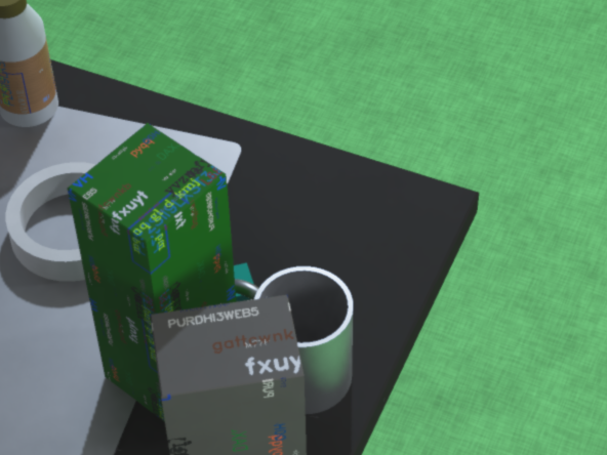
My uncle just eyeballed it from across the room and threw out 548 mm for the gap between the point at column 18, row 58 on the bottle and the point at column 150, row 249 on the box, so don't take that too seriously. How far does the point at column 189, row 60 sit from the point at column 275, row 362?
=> 1365 mm
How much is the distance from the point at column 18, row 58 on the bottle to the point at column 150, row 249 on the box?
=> 336 mm
